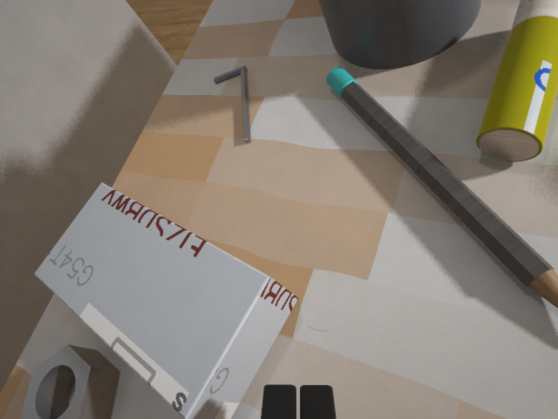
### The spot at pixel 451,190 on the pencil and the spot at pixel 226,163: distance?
110 mm

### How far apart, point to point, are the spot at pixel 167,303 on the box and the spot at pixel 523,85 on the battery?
147 mm

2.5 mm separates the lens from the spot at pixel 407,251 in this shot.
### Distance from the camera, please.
It looks closer to 147 mm, so I'd double-check that 2.5 mm.

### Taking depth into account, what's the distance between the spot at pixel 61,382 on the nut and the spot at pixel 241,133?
144 mm

